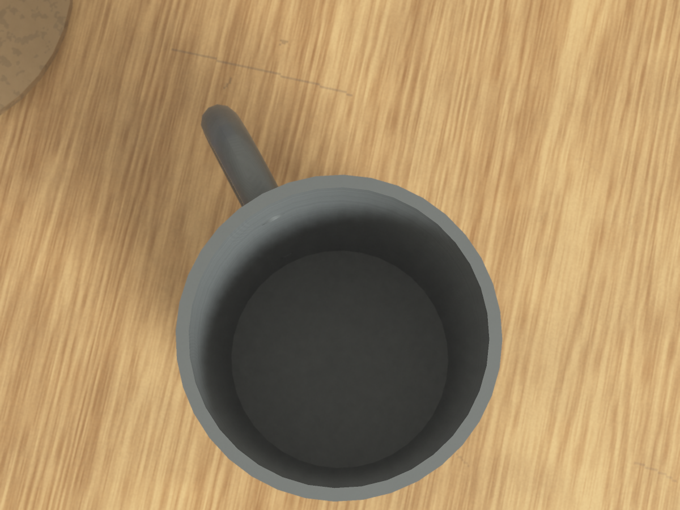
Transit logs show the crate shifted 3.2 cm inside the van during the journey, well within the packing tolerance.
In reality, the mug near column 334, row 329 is 7.4 cm wide.
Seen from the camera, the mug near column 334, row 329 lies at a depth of 38.1 cm.
